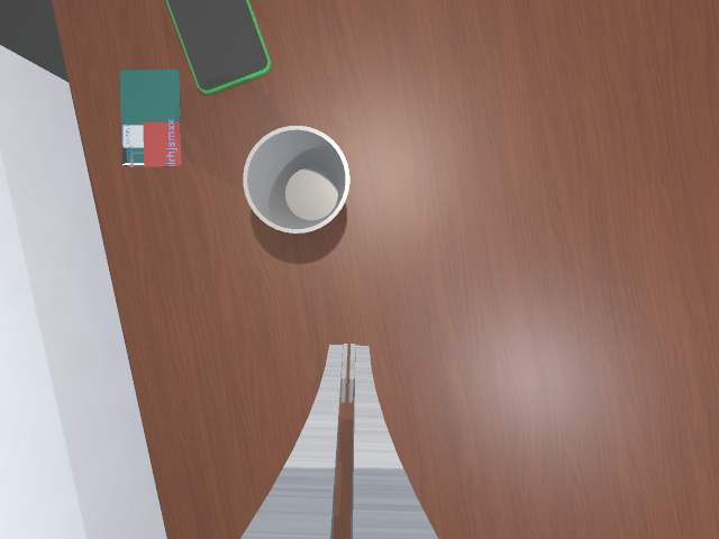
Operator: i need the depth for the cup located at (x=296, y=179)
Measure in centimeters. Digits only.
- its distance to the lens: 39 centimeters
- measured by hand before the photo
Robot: 39
